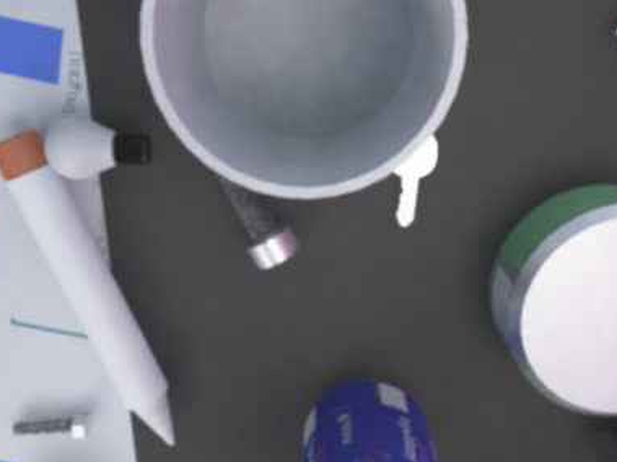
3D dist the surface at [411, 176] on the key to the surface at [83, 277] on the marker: 0.13 metres.
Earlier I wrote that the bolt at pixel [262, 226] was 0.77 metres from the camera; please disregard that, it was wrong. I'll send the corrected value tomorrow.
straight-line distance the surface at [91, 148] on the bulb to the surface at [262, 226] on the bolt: 0.07 metres.
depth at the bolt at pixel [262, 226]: 0.25 metres.
